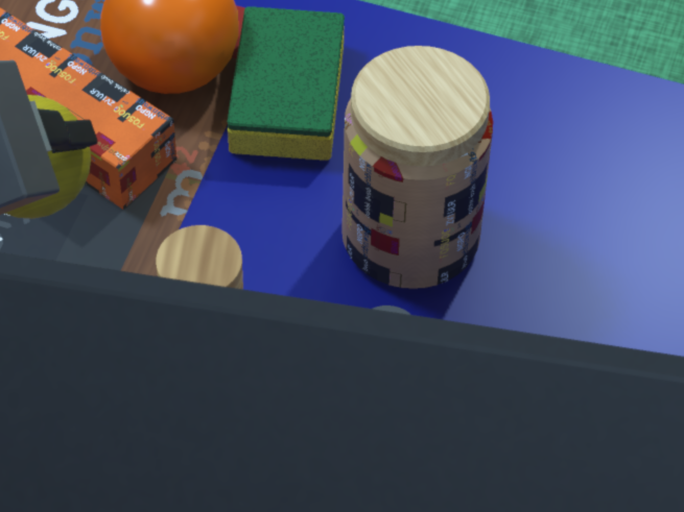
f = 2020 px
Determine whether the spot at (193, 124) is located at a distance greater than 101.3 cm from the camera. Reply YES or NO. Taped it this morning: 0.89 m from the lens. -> NO
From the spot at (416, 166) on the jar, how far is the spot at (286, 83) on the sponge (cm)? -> 12.1 cm
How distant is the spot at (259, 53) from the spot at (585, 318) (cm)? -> 18.6 cm
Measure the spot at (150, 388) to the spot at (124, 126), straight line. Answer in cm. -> 42.6 cm
